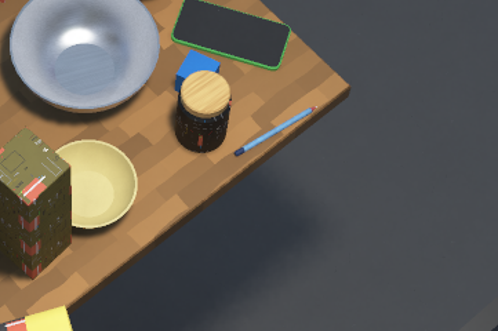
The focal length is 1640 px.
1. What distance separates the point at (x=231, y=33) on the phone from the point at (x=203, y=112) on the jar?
20 centimetres
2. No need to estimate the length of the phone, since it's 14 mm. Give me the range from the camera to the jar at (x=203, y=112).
194 centimetres
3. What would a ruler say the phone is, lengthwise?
That 14 mm doesn't fit this picture. I'd estimate 14 centimetres.
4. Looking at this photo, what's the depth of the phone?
211 centimetres
